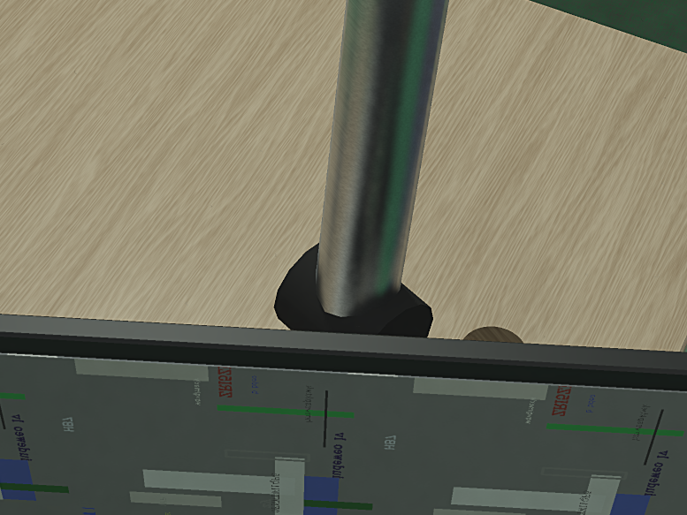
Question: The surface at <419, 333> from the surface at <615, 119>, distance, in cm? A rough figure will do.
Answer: About 40 cm.

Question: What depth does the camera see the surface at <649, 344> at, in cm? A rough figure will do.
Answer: About 109 cm.

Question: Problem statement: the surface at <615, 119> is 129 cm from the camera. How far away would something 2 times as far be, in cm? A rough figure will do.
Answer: 258 cm.

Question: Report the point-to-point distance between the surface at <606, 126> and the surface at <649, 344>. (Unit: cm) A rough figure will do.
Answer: About 21 cm.

